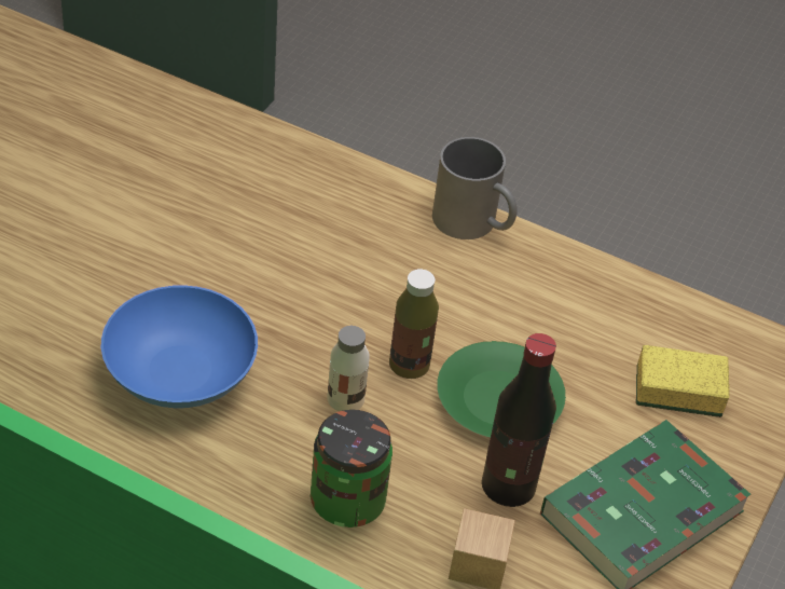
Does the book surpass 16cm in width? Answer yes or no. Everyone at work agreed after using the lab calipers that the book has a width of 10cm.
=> no
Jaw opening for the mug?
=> 7cm
